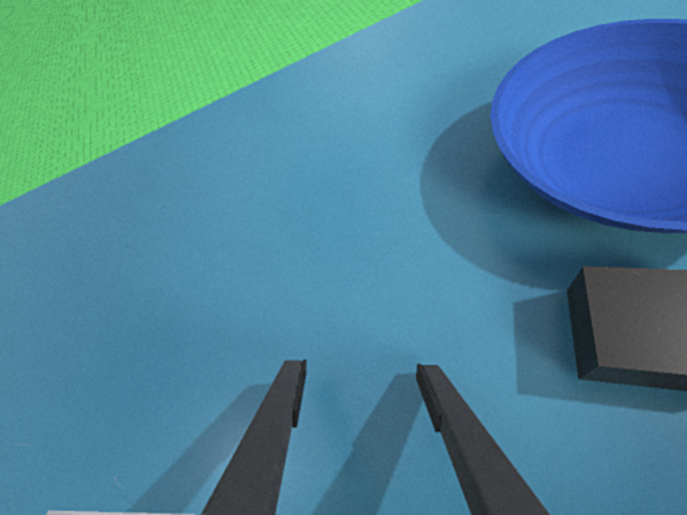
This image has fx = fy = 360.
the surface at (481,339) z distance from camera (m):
0.139
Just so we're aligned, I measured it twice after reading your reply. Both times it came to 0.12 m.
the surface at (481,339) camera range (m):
0.12
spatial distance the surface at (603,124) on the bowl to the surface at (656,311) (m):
0.087
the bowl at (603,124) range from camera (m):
0.147
